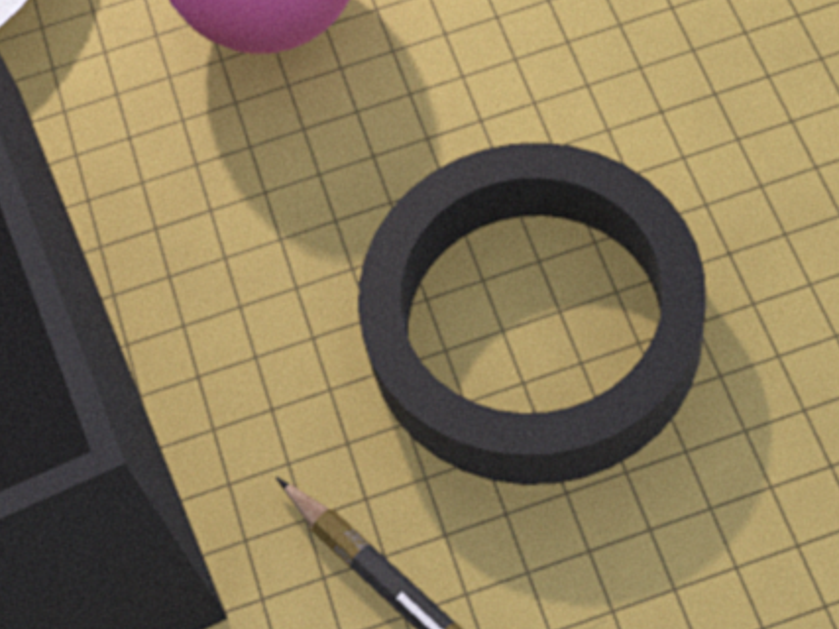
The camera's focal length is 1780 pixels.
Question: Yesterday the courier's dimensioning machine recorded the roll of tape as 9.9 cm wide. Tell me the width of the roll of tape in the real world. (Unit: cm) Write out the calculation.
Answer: Actual span ≈ 9.9 cm, as given
So the width is 9.9 cm.
